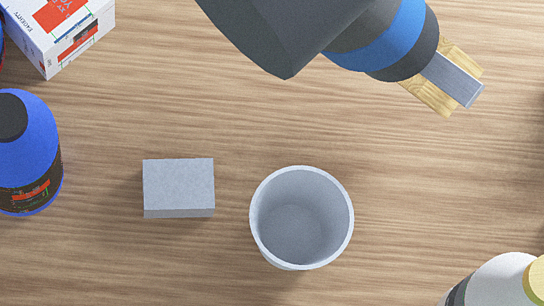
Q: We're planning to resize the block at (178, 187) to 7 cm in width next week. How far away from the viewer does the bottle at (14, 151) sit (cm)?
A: 108 cm.
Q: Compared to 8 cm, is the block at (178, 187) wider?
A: No.
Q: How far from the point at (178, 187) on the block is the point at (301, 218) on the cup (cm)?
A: 10 cm.
